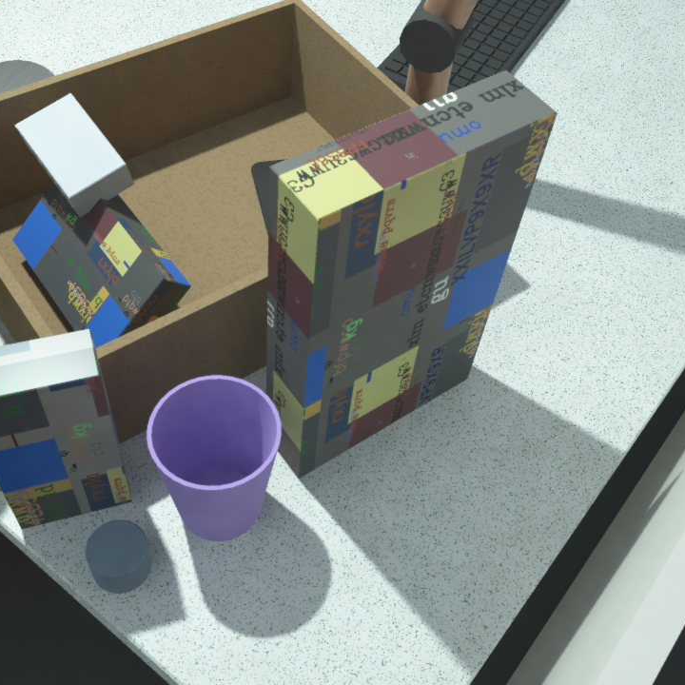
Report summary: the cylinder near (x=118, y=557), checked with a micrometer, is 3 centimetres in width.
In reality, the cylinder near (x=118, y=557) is 3 centimetres wide.
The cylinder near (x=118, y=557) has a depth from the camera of 46 centimetres.
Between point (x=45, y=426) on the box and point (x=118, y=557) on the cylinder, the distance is 9 centimetres.
